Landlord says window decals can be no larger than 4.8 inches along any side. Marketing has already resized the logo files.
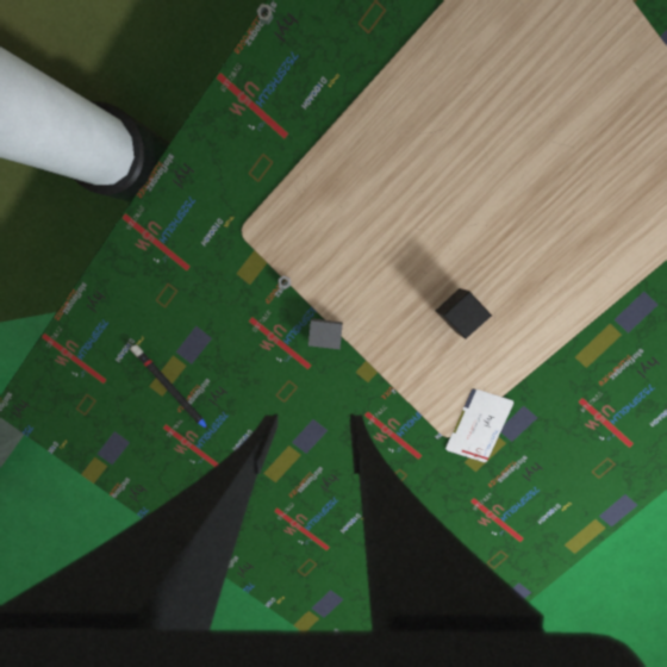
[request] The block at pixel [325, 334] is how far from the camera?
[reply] 15.8 inches
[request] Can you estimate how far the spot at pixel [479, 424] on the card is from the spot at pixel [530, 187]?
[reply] 10.8 inches
